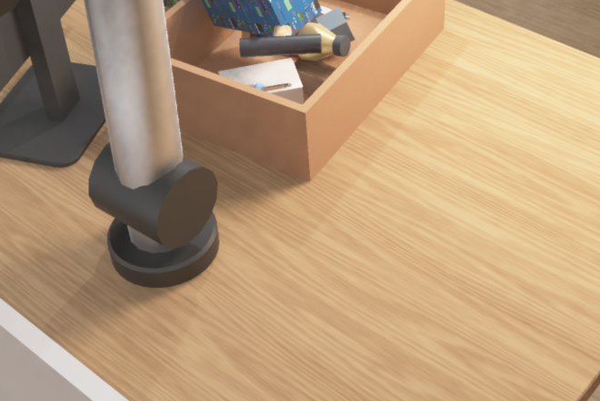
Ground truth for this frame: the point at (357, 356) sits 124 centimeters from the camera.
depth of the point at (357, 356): 124 centimeters
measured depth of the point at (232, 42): 170 centimeters
